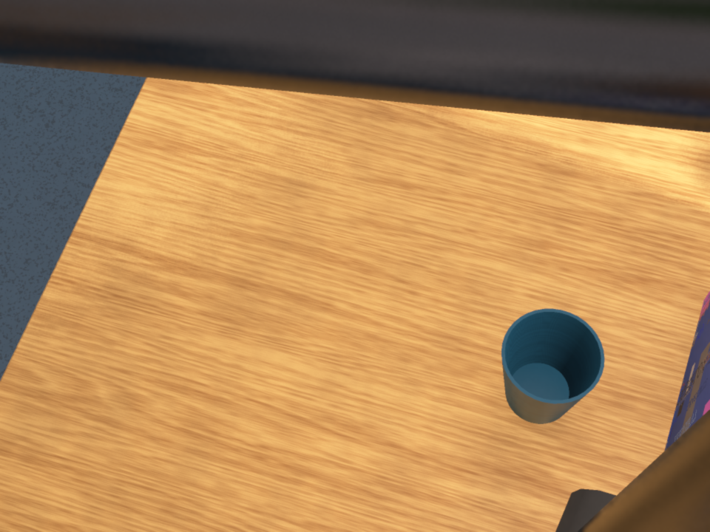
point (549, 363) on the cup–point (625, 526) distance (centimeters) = 39.9
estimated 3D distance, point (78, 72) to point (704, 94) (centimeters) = 188.1
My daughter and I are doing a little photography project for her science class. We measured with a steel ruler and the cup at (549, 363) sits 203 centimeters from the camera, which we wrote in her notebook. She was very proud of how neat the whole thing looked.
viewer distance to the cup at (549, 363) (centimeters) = 203
